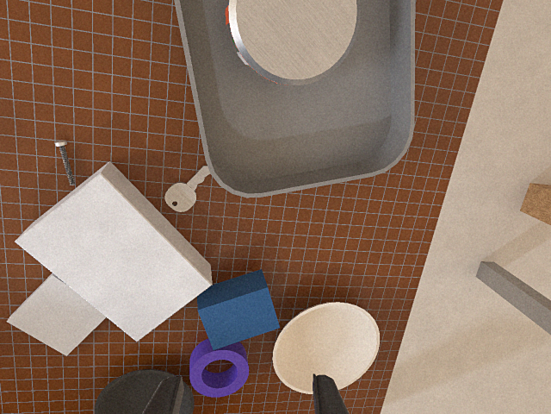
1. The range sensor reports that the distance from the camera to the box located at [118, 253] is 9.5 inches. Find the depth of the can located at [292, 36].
8.4 inches
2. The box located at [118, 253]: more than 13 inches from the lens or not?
no
